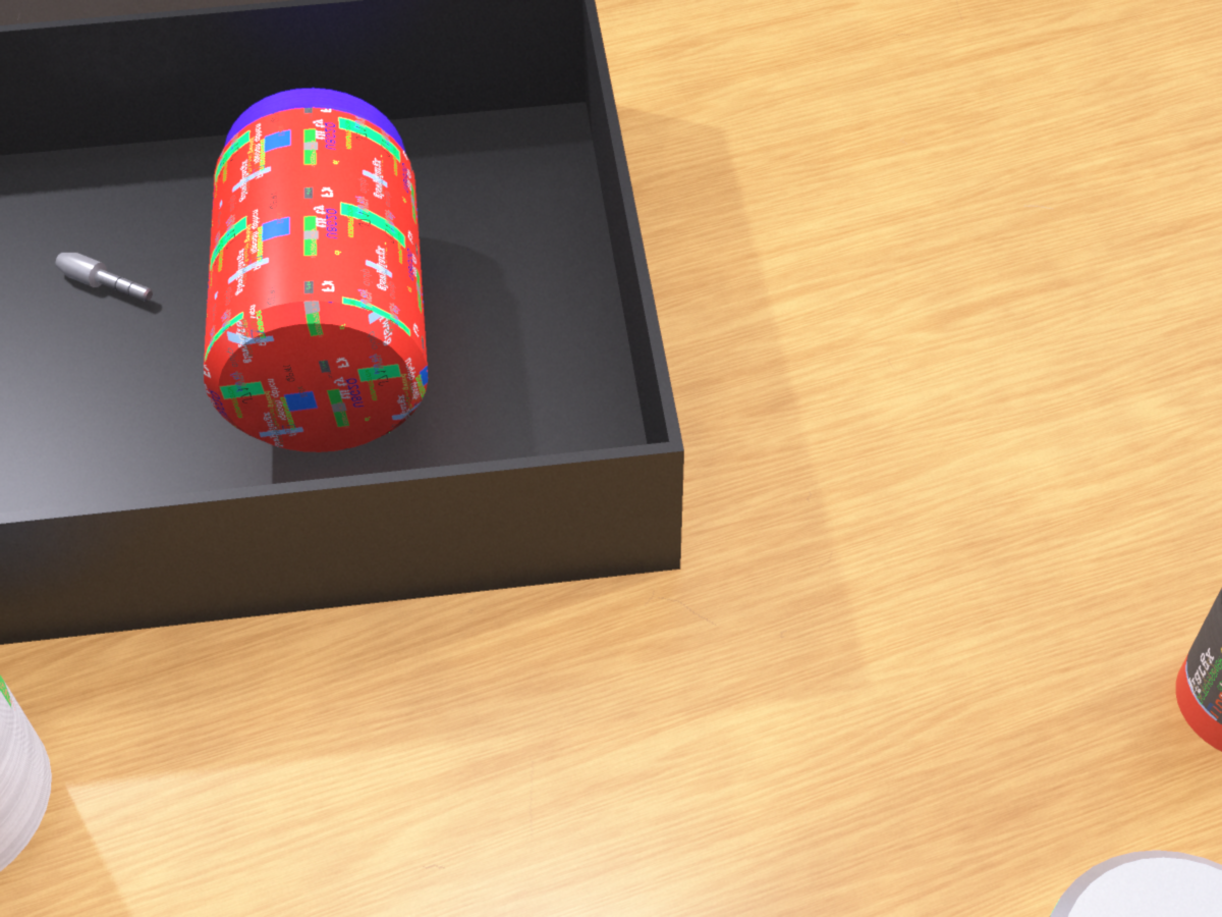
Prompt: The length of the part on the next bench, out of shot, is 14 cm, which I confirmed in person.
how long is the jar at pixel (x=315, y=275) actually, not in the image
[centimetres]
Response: 16 cm.

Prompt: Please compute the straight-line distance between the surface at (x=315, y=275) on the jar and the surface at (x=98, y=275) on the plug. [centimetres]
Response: 17 cm.

